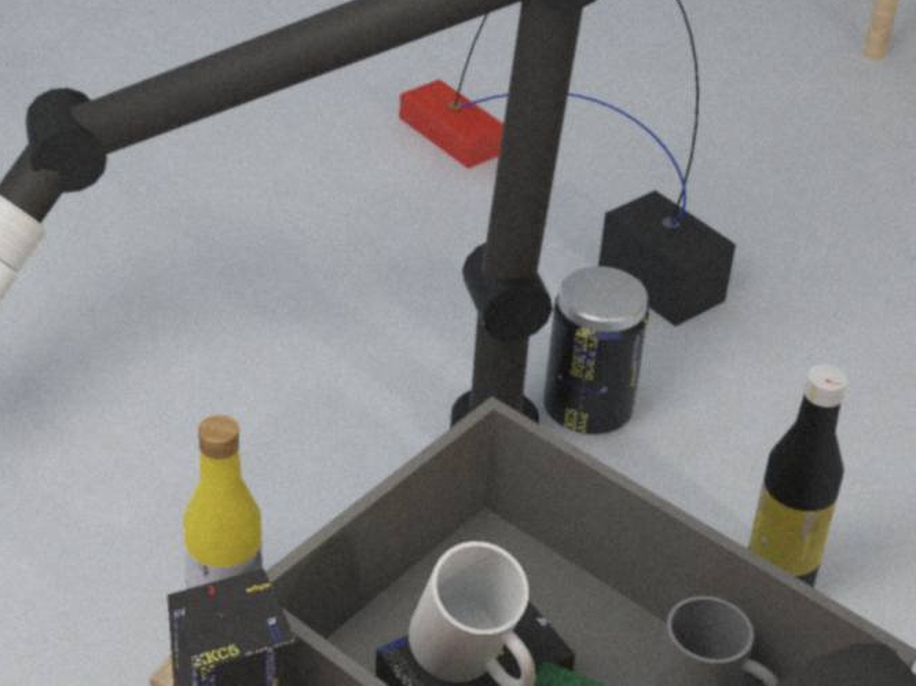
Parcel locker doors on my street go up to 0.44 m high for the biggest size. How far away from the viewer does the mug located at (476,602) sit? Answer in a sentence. The camera sees the mug located at (476,602) at a depth of 1.33 m.
